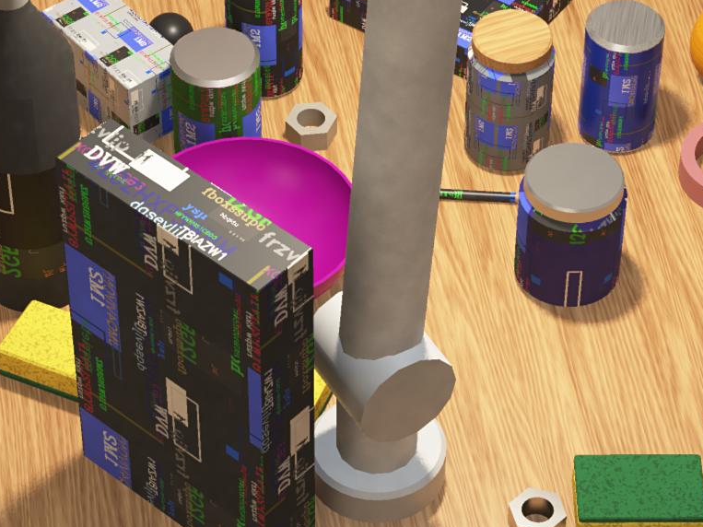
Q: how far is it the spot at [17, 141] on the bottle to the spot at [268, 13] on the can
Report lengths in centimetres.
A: about 32cm
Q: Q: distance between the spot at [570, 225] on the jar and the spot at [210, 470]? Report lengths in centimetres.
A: about 37cm
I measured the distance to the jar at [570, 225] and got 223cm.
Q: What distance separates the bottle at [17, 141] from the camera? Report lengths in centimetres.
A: about 216cm
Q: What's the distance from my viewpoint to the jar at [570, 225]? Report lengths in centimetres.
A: 223cm
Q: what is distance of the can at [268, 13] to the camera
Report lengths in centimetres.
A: about 239cm
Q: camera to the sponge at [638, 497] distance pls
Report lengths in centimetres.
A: about 212cm
